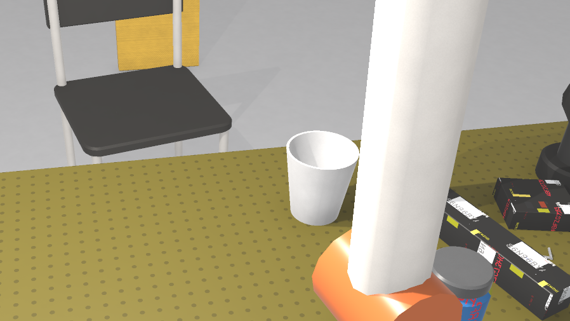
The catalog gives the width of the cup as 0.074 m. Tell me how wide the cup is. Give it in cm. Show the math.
Actual size = 7.4 cm, as given
There's nothing to calculate: the width is 7.4 cm.
